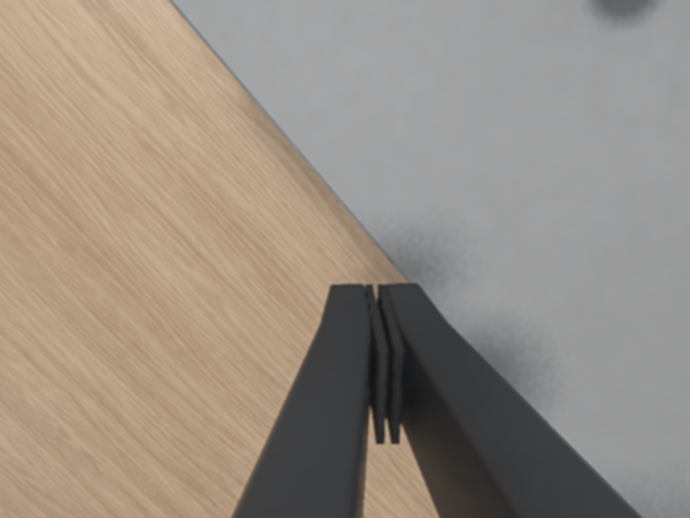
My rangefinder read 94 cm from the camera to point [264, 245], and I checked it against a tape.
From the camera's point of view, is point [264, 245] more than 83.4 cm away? Yes
